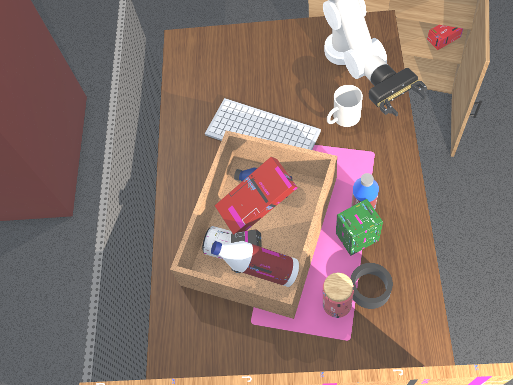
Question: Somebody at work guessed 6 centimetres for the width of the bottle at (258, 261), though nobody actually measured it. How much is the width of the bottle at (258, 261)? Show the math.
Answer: Distance ~ 137.8 cm
Edges: (249, 275), (259, 246)
Size in pixels = sqrt((259 - 249)**2 + (275 - 246)**2) = 31 px
Focal length ~ 620 px
Real size = distance * size in pixels / focal length = 137.8 * 31 / 620 = 6.9 cm
